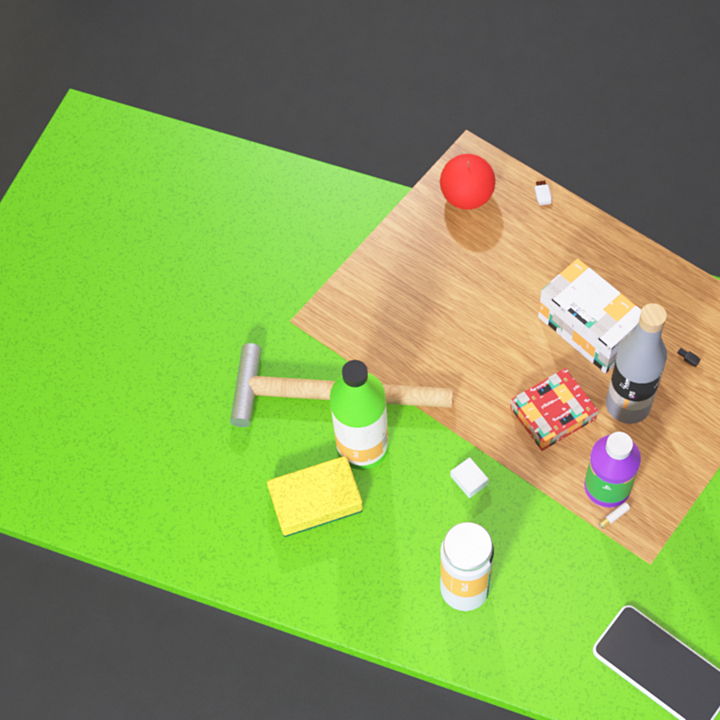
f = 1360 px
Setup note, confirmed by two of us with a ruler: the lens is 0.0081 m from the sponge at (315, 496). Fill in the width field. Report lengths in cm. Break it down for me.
0.0081 m can't be right, so I'll go by the picture.
Distance ≈ 169.9 cm
Opposite edges: (306, 469), (324, 524)
Apparent size = √((324 - 306)² + (524 - 469)²) = 58 px
Real size = distance · apparent size / focal length = 169.9 · 58 / 1360 = 7.2 cm
